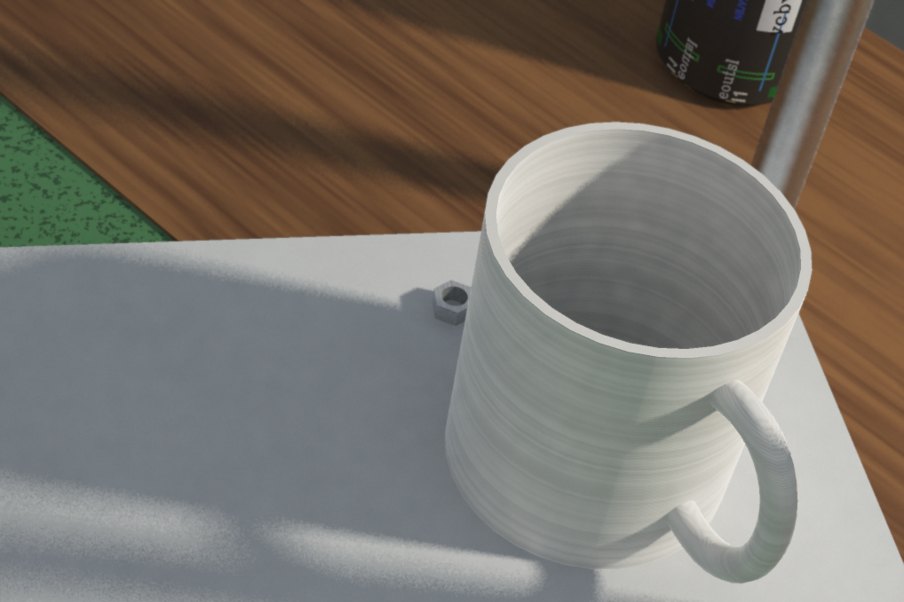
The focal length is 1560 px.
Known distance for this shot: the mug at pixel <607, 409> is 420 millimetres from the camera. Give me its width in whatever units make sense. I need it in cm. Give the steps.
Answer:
Distance = 42.0 cm (given)
Edges: (464, 331), (777, 362)
Apparent size = √((777 - 464)² + (362 - 331)²) = 315 px
Physical size = distance × apparent size / focal length = 42.0 × 315 / 1560 = 8.5 cm
